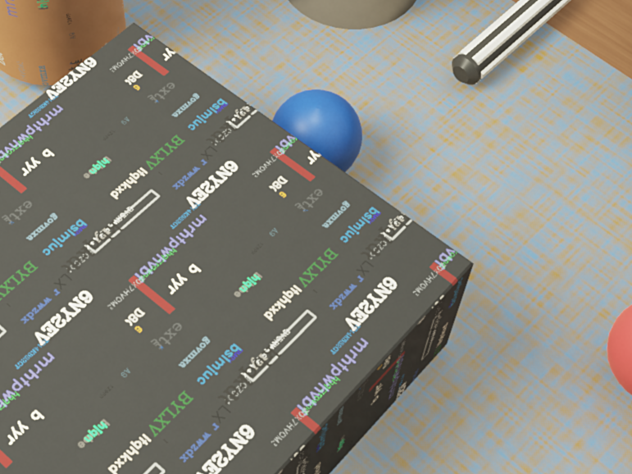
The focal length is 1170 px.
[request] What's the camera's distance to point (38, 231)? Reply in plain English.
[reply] Maybe 39.1 centimeters.
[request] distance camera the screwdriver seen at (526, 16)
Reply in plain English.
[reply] Roughly 51.6 centimeters from the viewpoint.
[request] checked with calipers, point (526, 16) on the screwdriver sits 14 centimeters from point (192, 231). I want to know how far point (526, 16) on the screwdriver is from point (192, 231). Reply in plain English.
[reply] That's given as 14 centimeters.
